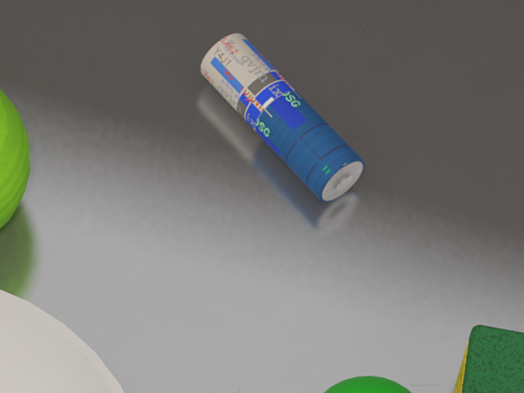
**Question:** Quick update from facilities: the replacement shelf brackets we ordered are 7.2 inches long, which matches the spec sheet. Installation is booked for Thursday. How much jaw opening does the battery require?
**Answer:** The true width of the battery is 0.8 inches.

